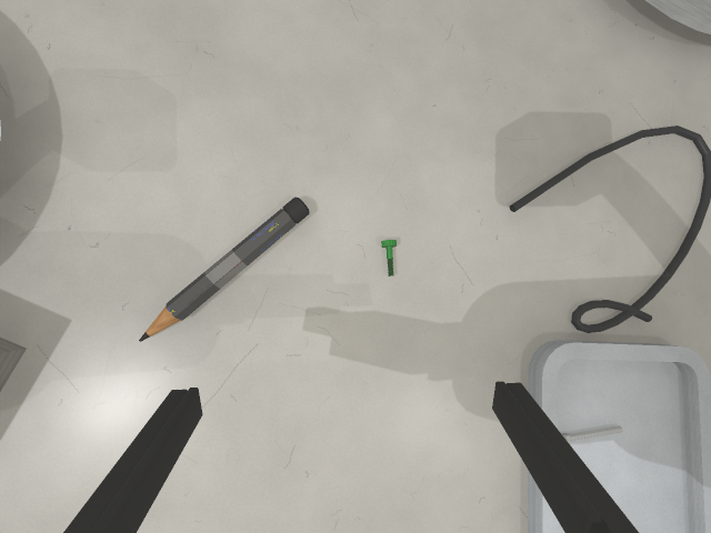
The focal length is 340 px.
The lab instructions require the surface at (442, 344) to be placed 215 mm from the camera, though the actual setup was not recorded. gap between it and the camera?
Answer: 163 mm from the camera.
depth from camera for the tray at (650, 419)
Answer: It's roughly 172 mm from the lens.
